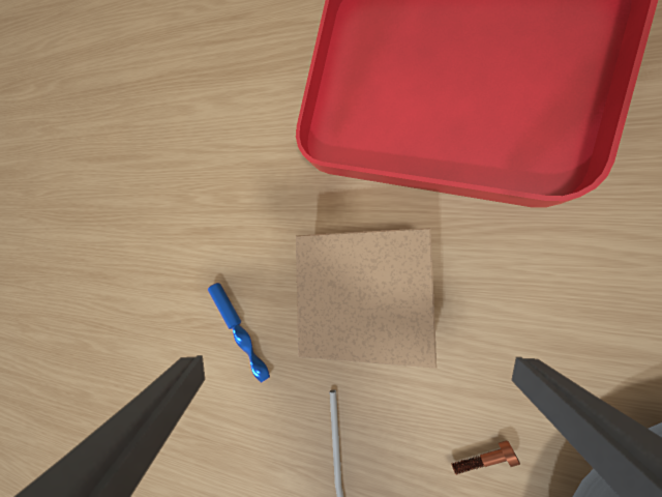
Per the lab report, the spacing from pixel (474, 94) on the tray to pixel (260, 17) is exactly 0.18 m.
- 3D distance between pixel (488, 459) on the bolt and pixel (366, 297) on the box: 0.117 m
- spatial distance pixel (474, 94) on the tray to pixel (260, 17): 0.18 m
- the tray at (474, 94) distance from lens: 0.166 m
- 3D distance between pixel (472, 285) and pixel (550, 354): 0.056 m
